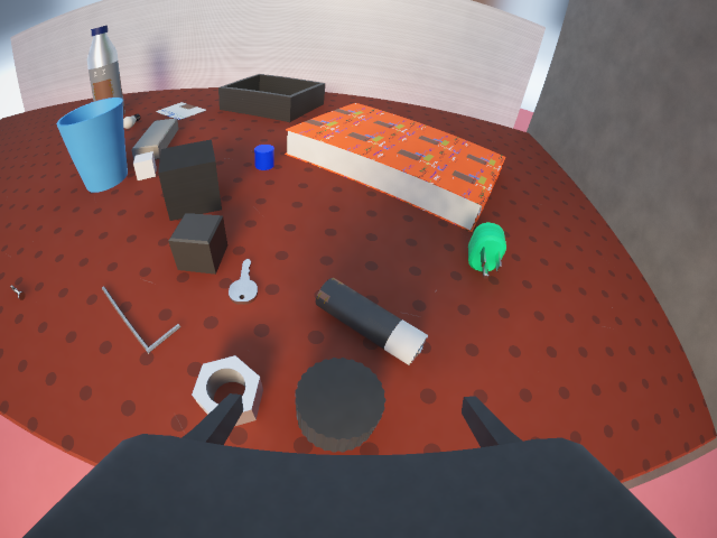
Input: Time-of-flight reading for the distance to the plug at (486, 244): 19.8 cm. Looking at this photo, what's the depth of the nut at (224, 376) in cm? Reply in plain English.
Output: The camera is 13.4 cm from the nut at (224, 376).
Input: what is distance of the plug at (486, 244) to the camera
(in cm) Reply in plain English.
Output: Using the given value, 19.8 cm.
